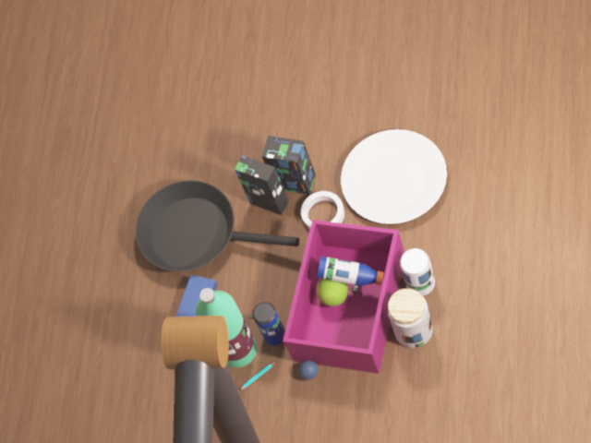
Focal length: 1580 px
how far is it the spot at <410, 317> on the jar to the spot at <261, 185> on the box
0.49m
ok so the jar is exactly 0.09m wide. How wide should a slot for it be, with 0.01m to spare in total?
0.1m
